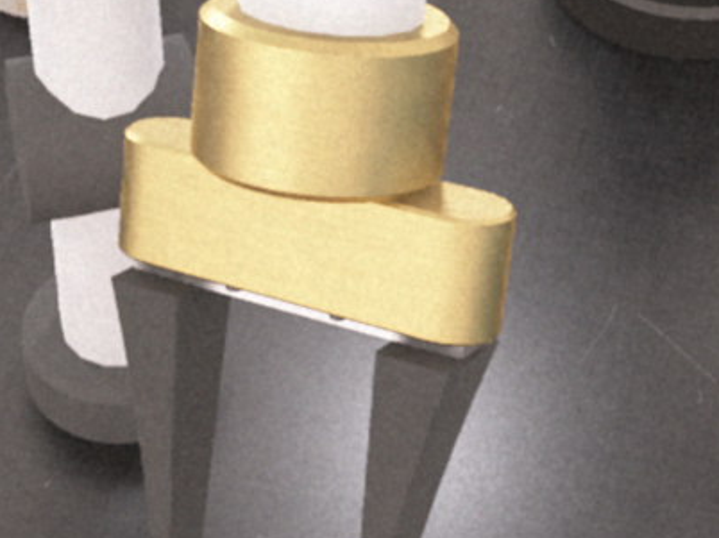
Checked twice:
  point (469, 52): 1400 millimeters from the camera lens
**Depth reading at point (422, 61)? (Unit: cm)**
approx. 73.9 cm

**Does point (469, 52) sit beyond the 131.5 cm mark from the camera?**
yep

